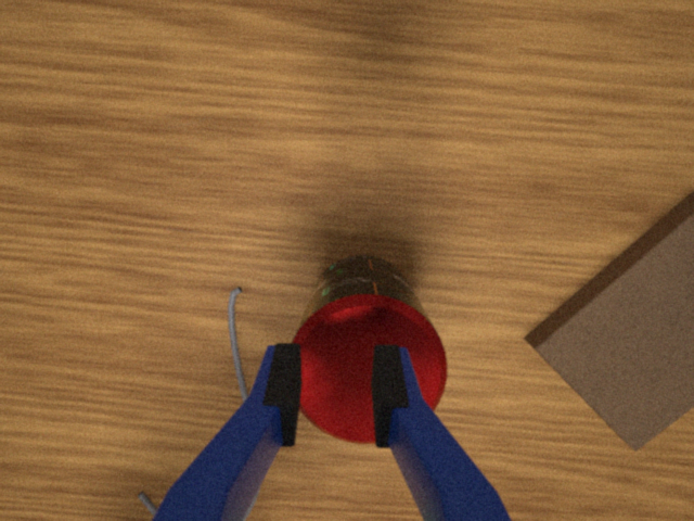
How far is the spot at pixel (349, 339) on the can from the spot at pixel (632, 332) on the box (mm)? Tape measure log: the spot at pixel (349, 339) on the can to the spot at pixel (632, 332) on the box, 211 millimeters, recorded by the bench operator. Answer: 211 millimeters
